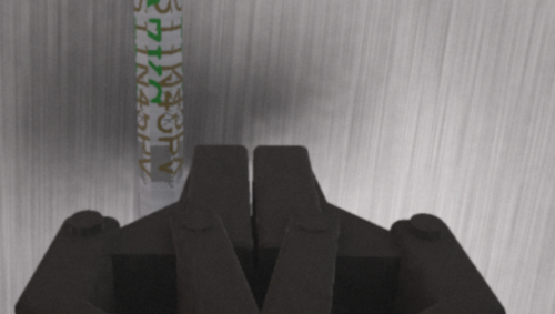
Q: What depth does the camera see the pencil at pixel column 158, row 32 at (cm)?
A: 13.1
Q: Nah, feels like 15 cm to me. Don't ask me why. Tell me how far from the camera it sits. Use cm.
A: 13.1
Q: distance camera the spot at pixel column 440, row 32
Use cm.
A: 15.1
